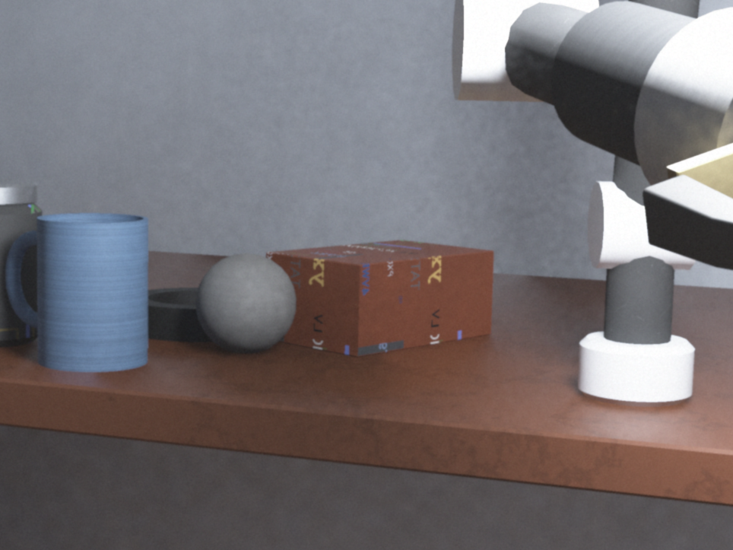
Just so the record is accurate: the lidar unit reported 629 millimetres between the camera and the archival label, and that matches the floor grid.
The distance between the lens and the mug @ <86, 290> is 929 millimetres.
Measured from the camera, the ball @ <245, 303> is 976 millimetres away.
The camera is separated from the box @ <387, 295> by 1024 millimetres.
